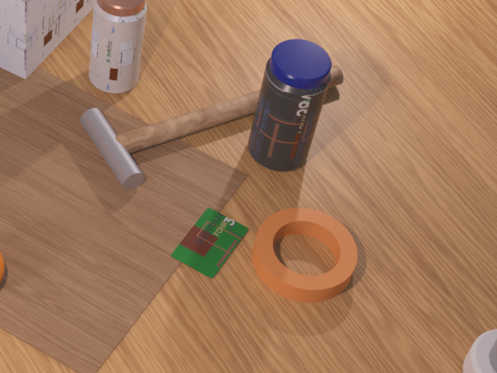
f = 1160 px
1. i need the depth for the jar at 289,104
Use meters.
about 1.28 metres
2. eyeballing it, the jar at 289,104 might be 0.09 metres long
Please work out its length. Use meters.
about 0.16 metres
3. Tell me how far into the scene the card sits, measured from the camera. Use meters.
about 1.29 metres
